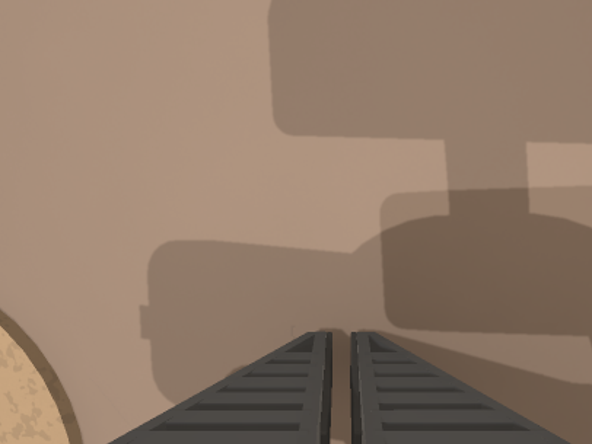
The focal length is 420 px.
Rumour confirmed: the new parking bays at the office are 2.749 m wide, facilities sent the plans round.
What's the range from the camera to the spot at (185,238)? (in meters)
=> 0.107 m
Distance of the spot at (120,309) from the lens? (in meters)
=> 0.116 m
